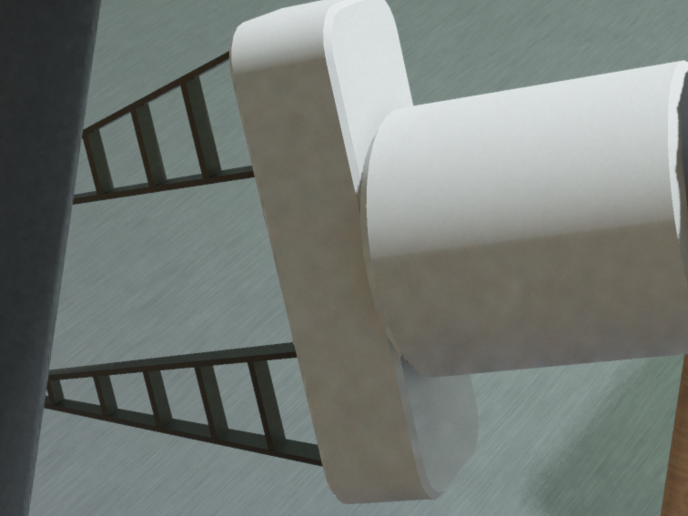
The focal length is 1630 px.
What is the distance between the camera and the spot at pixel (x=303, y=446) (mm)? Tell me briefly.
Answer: I'd say 455mm.
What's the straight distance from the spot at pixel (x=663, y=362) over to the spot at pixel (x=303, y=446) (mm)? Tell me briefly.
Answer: 1493mm
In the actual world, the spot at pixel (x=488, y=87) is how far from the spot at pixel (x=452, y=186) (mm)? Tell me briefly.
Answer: They're about 2063mm apart.
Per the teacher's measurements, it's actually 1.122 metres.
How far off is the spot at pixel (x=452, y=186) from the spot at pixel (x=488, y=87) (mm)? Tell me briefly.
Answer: According to the information above, 1122mm.
